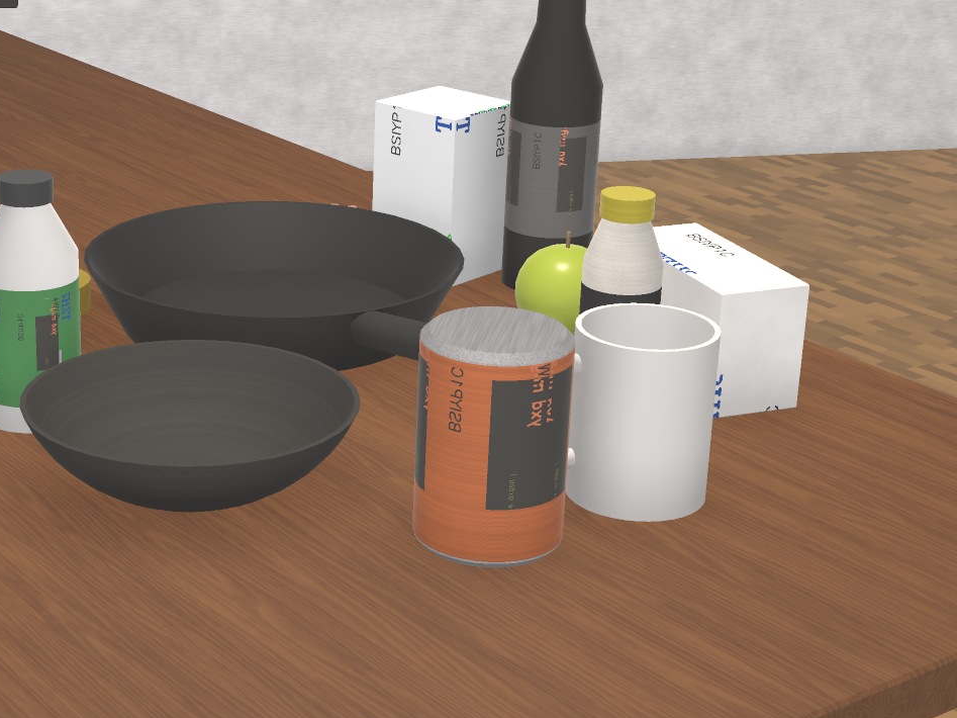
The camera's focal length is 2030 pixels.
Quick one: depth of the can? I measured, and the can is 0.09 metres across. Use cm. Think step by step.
True size ≈ 9.0 cm (given)
Edge pixels: (416, 433), (568, 440)
Apparent size = √((568 - 416)² + (440 - 433)²) = 152 px
Distance from the camera = focal length × true size / apparent size = 2030 × 9.0 / 152 = 120.2 cm
